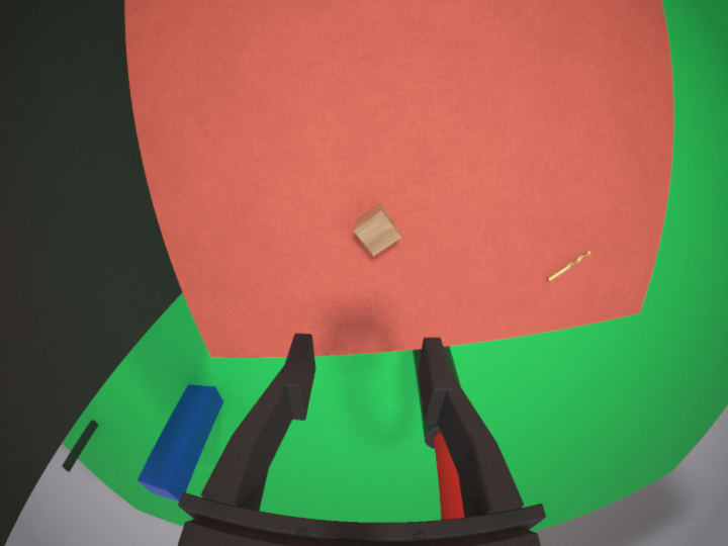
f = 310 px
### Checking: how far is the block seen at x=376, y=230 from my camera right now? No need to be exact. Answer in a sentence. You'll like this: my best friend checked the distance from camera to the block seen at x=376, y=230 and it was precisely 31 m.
31 m can't be right. It looks like about 31 centimeters.

